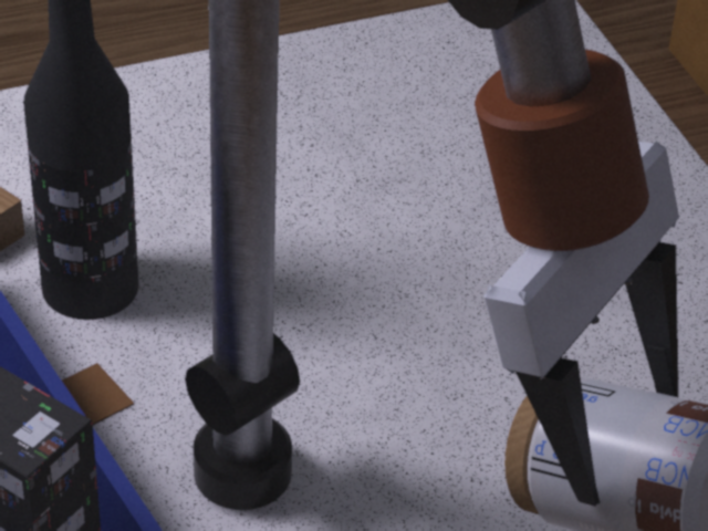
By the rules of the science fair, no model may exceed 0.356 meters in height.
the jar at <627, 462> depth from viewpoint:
1.011 meters
